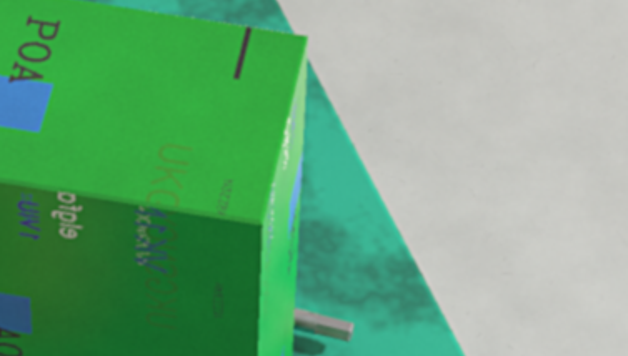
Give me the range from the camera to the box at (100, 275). ~803 mm.
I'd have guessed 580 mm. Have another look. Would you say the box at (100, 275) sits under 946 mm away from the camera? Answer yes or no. Yes.
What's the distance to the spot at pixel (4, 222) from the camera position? ~793 mm.
